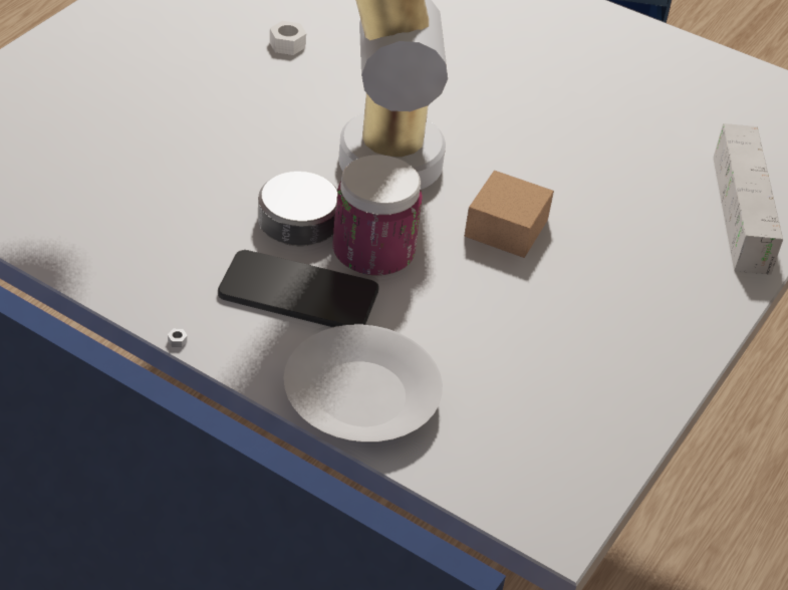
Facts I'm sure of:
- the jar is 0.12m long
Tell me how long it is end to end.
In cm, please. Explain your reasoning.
Physical span ≈ 12.0 cm (given)
No estimate is needed, so the answer is 12.0 cm.
